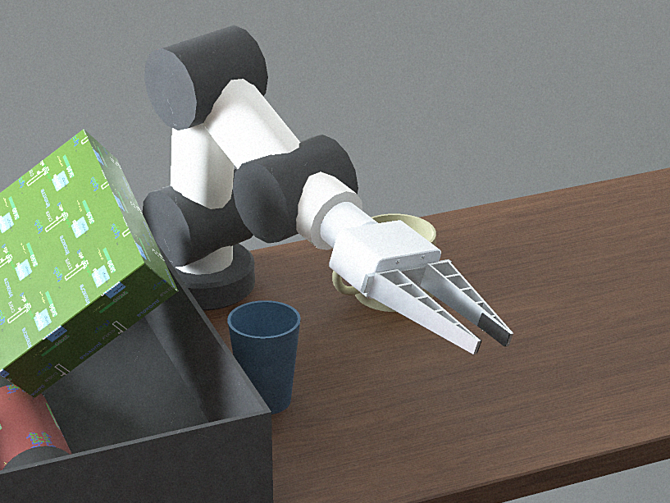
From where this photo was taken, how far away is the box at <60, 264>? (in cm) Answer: The depth is 162 centimeters.
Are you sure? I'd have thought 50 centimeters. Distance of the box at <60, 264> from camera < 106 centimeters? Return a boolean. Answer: False
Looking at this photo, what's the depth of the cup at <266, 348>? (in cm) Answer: Maybe 169 centimeters.
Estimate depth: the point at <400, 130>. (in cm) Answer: Its depth is about 456 centimeters.
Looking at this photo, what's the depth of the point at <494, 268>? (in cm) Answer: About 200 centimeters from the camera.
